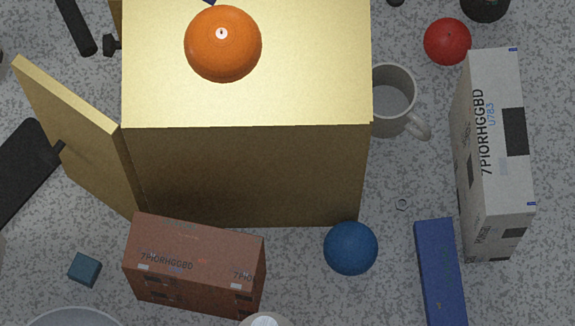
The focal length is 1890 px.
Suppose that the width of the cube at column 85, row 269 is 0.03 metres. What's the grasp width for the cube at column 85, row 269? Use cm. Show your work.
Actual span = 3.0 cm (from the question)
Answer: 3.0 cm
